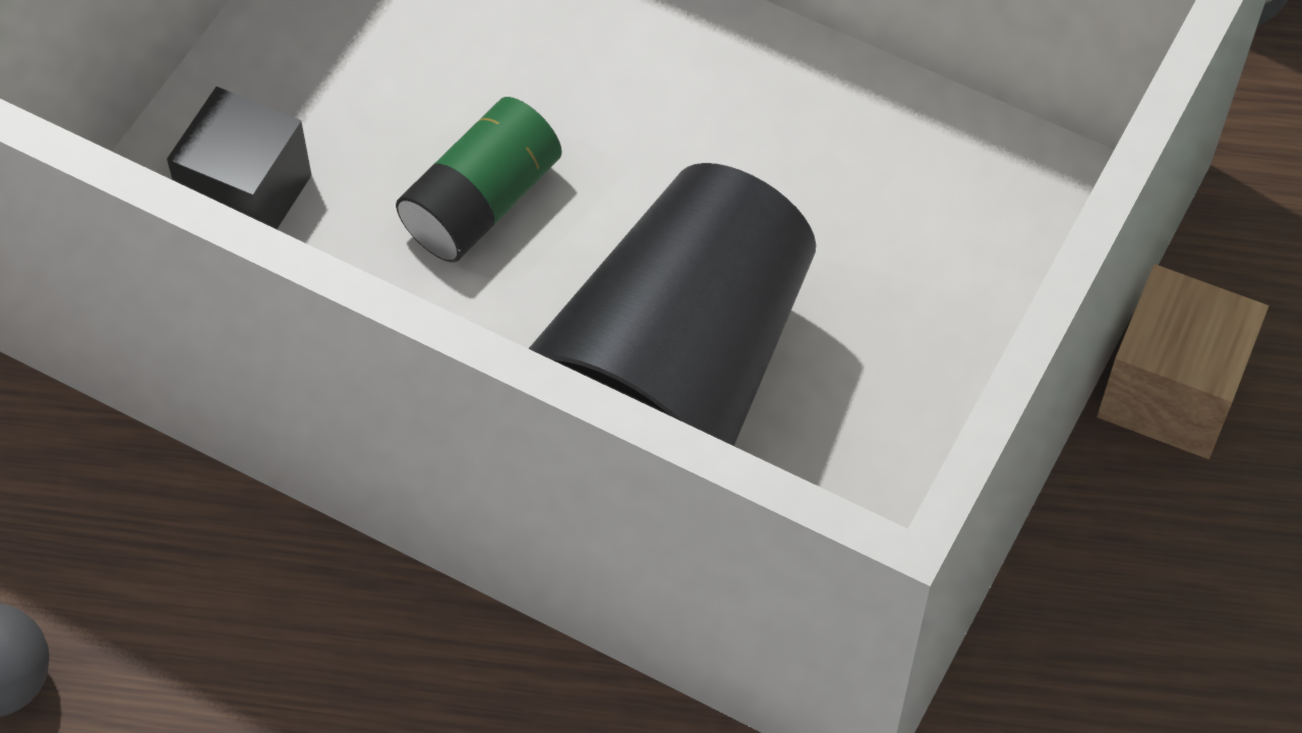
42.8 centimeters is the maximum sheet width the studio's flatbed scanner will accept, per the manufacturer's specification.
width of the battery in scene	3.2 centimeters.
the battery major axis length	6.8 centimeters.
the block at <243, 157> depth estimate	100.2 centimeters.
